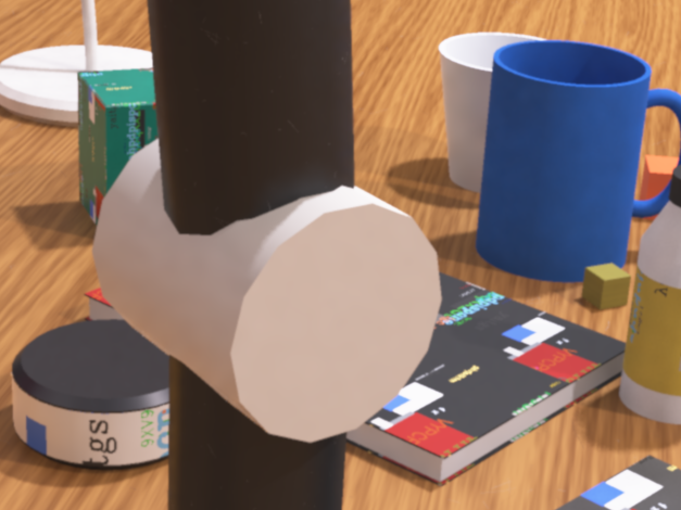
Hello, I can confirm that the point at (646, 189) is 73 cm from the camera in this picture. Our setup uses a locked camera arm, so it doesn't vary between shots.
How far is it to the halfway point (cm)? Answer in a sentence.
Going by the figure you gave, it's 36.5 cm.

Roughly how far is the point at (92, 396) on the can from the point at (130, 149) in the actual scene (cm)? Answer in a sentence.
I get 18.3 cm.

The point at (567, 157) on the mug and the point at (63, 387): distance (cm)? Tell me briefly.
23.4 cm

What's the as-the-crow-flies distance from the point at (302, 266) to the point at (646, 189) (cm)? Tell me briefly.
42.4 cm

